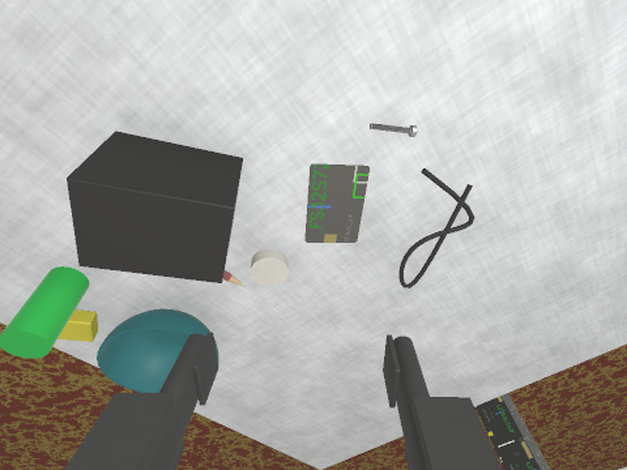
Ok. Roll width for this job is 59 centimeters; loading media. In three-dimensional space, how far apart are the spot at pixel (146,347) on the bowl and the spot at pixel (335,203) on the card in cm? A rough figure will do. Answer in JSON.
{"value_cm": 28}
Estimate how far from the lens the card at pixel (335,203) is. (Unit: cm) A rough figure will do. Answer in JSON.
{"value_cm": 33}
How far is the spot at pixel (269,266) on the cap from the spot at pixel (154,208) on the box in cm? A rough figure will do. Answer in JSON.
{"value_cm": 15}
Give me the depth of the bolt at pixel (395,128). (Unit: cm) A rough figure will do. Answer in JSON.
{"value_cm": 29}
